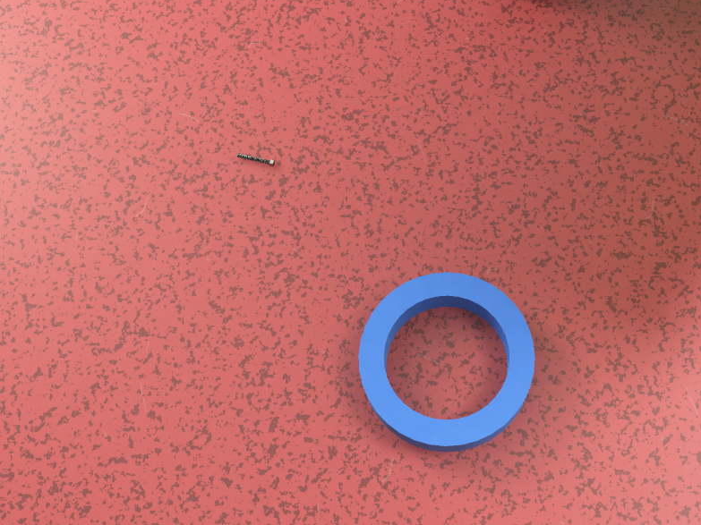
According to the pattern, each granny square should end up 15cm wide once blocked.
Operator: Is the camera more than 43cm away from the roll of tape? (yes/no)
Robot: Yes
